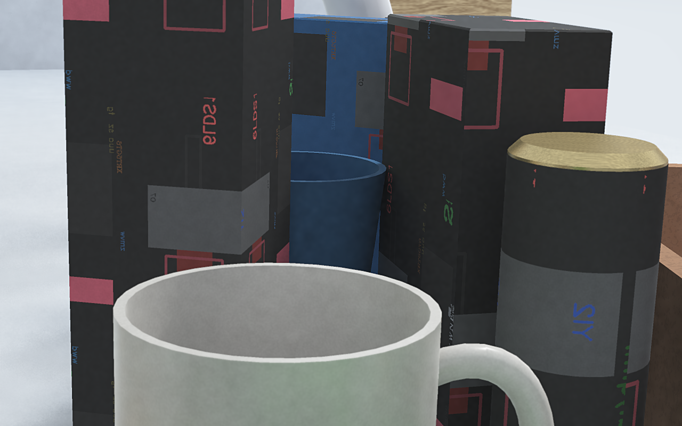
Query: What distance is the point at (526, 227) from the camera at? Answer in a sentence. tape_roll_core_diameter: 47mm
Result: It's 370mm away.
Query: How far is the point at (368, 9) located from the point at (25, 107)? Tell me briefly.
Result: Around 790mm.
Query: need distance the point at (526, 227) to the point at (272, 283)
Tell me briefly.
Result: About 86mm, straight-line.
